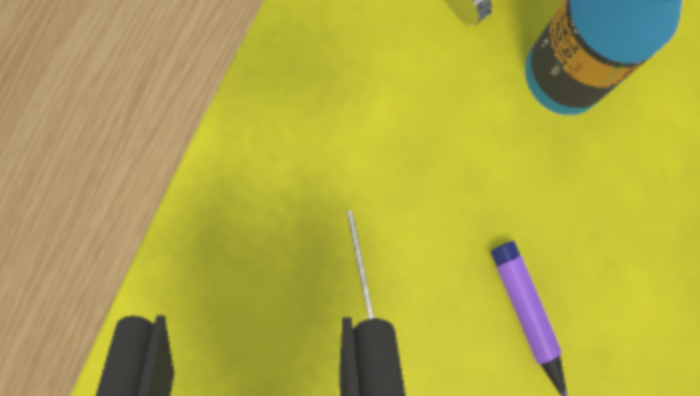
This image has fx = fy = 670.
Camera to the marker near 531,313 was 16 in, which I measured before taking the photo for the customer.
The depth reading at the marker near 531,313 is 16 in.
